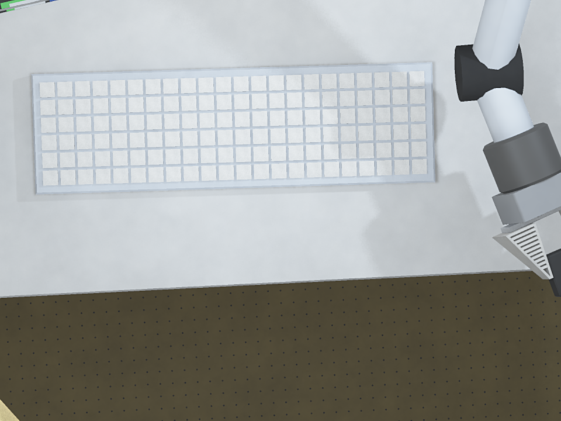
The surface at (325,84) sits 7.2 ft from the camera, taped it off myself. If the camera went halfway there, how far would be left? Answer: 3.6 ft.
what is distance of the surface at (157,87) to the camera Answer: 7.2 ft.
